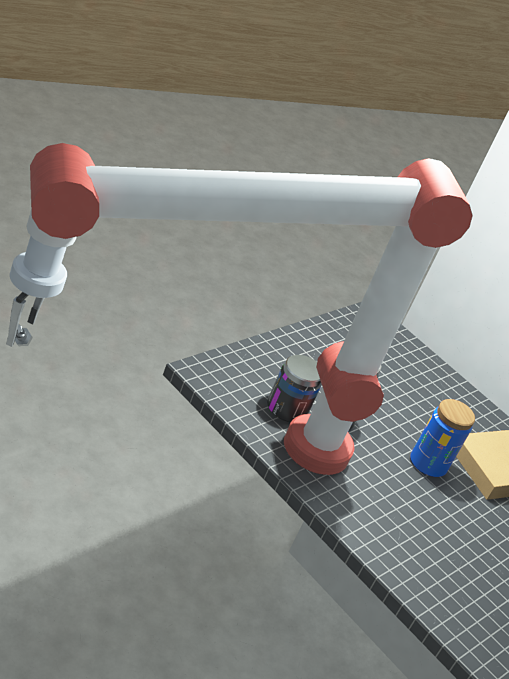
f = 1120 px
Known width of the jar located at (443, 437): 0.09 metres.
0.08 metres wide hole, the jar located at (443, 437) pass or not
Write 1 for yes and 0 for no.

0

